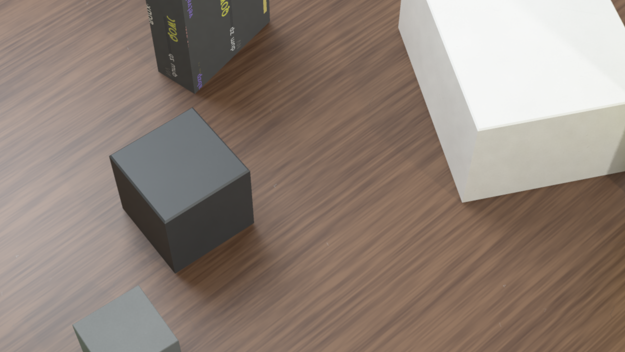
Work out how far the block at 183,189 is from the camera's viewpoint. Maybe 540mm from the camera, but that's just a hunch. 492mm
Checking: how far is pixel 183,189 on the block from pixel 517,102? 160mm
